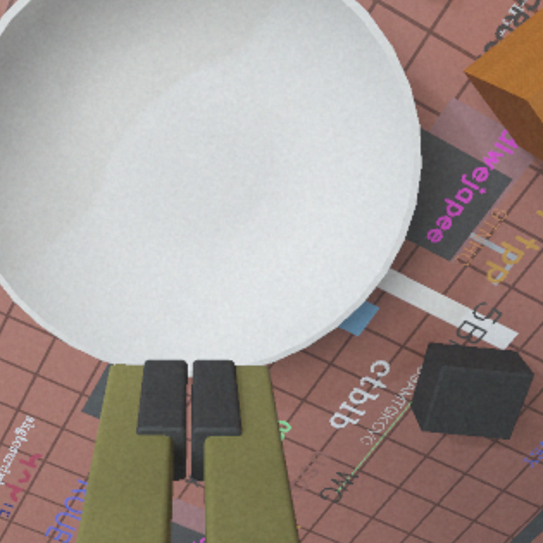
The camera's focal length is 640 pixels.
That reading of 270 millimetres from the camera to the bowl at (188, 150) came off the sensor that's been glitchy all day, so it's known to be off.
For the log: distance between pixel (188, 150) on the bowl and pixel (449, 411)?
Roughly 186 millimetres in a straight line.
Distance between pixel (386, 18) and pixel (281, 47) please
Roughly 48 millimetres in a straight line.
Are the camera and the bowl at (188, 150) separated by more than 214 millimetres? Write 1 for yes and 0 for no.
1
